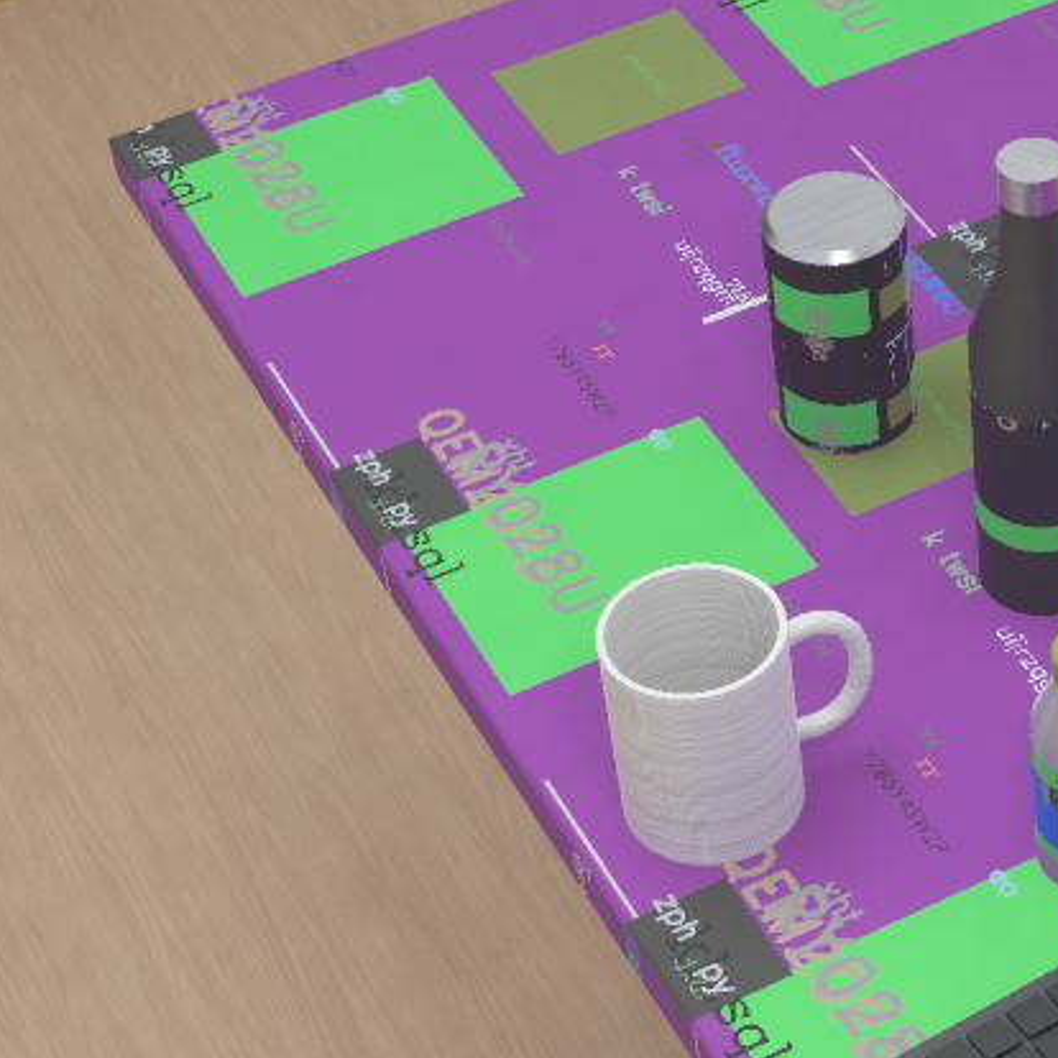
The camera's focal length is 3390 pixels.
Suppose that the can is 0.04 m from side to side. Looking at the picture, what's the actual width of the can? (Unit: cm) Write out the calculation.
Actual size = 4.0 cm (your figure)
Answer: 4.0 cm
